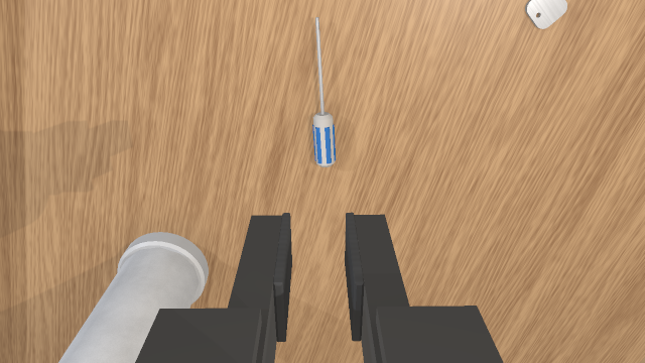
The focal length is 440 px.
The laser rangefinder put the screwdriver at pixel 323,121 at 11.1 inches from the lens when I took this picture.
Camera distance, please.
11.1 inches.
